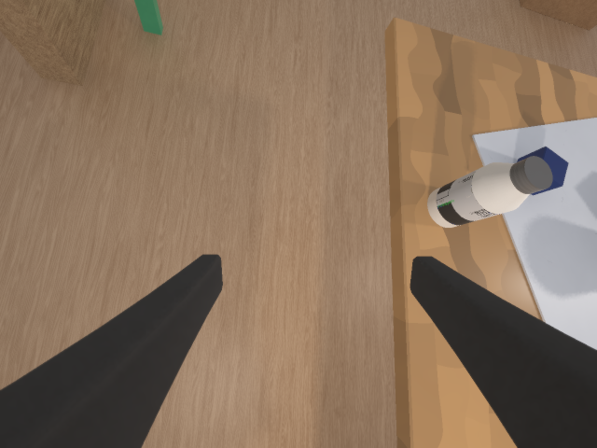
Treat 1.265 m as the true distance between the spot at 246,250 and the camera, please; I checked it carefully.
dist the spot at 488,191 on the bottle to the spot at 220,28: 1.657 m.
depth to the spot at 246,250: 1.265 m.
